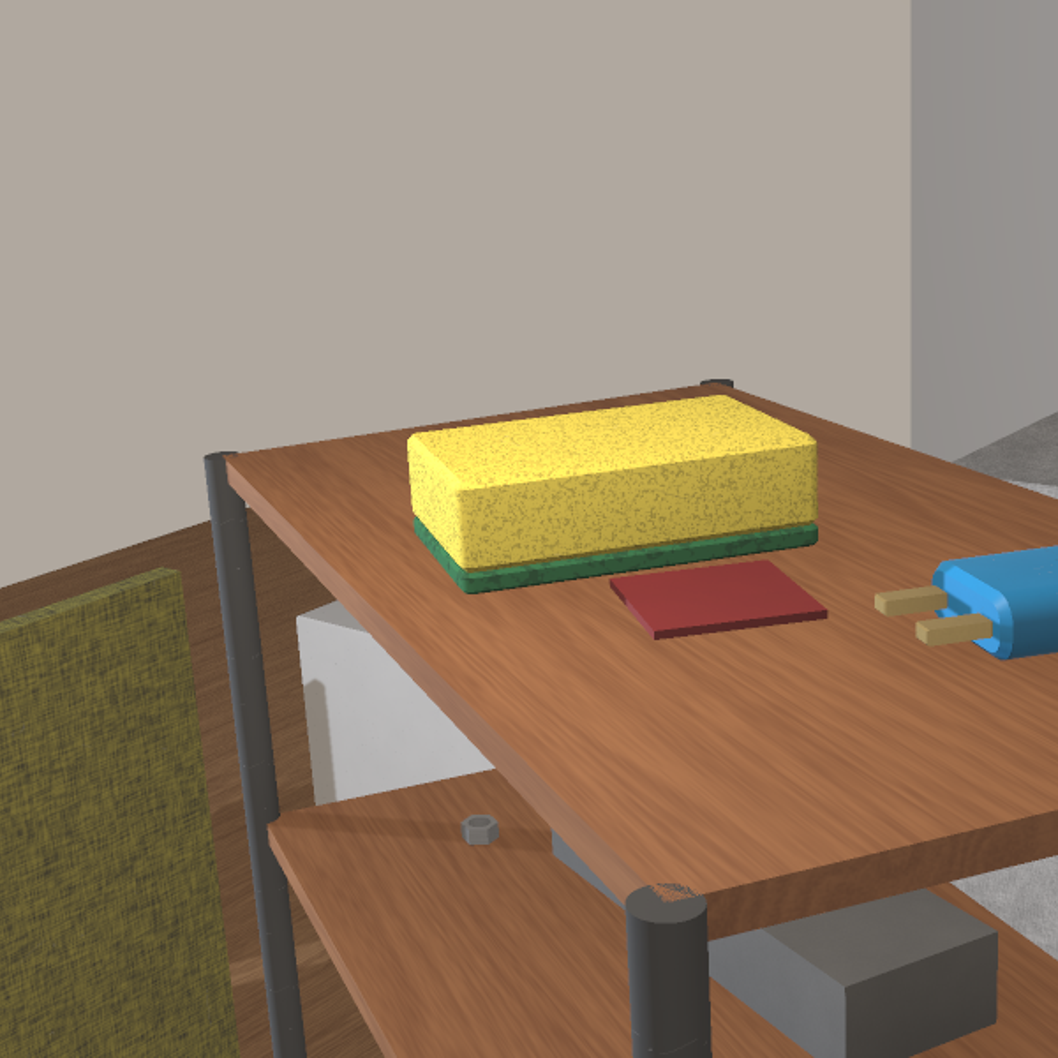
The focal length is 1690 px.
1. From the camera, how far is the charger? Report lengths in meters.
0.386 m
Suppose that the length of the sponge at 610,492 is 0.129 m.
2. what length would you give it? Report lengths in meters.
0.129 m
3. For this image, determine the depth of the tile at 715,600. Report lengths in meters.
0.481 m
